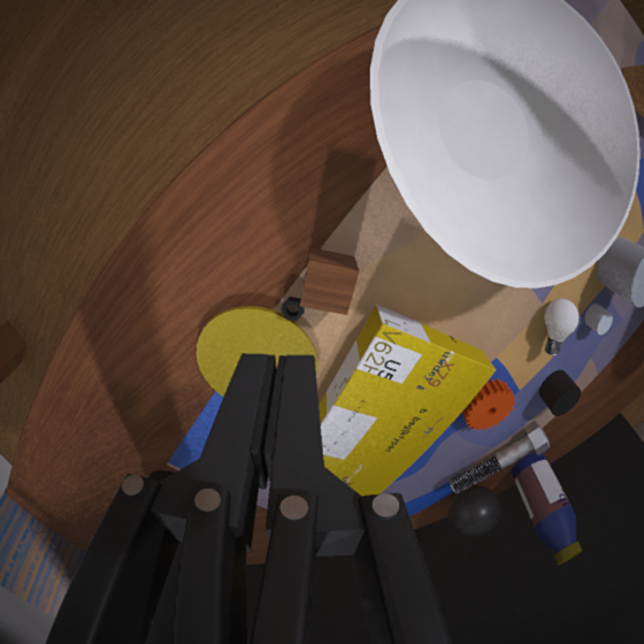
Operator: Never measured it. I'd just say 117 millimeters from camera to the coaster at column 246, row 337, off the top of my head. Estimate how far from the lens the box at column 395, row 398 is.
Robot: 196 millimeters
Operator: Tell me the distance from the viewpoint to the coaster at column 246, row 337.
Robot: 200 millimeters
